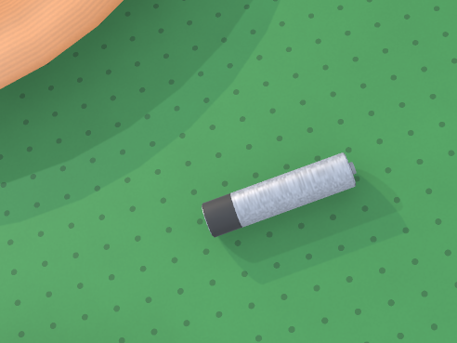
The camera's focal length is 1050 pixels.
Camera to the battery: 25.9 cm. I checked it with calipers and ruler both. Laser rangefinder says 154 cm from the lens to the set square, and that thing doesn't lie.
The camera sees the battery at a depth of 25.9 cm.
